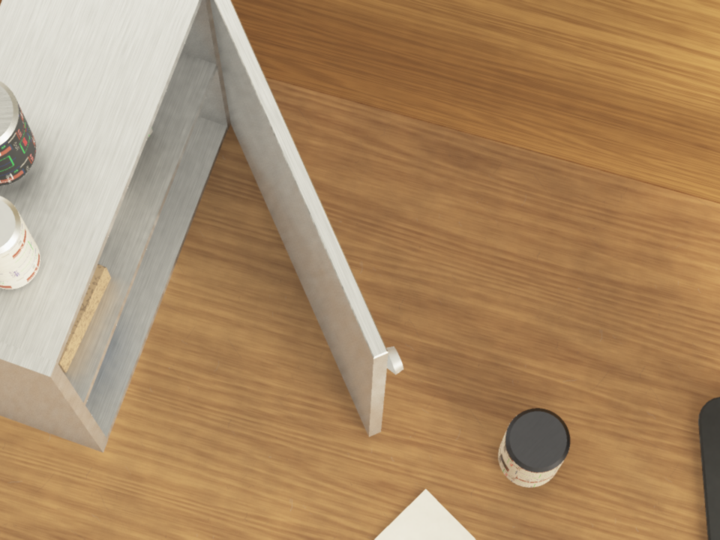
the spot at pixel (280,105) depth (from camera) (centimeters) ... 256
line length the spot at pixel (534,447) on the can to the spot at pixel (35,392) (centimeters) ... 51
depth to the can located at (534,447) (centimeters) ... 236
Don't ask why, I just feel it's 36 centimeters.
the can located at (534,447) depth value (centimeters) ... 236
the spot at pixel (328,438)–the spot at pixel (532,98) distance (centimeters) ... 55
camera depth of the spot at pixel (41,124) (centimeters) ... 209
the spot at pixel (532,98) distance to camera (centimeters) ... 280
